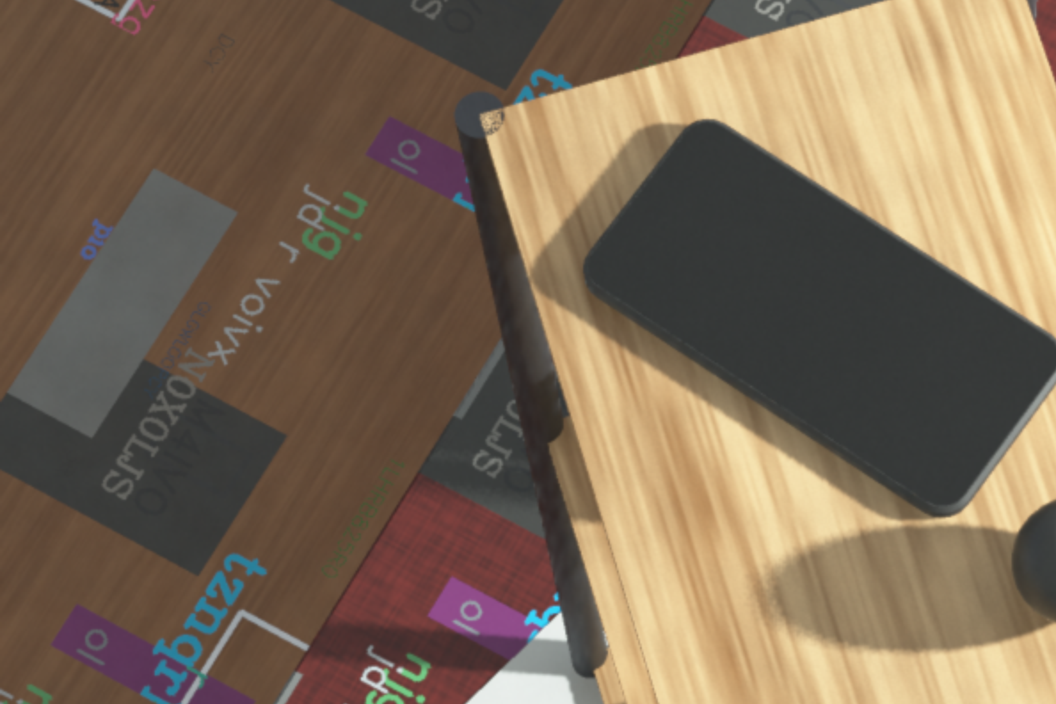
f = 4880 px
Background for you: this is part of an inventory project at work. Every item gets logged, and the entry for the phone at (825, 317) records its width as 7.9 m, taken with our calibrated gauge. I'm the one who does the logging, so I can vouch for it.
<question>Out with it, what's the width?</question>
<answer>That 7.9 m doesn't fit this picture. I'd estimate 0.07 m.</answer>
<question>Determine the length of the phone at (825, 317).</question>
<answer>0.15 m</answer>
